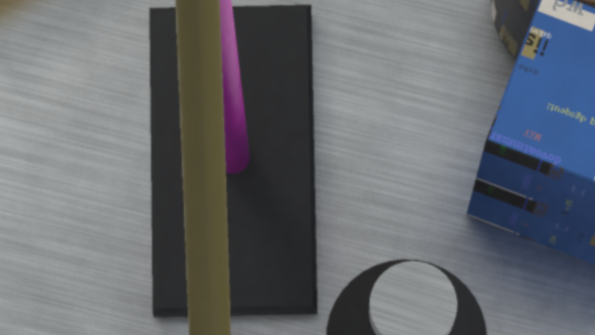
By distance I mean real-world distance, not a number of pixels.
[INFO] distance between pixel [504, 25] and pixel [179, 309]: 17.7cm
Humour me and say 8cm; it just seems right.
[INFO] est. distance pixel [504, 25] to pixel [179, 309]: 17.7cm
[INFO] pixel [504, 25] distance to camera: 134.1cm
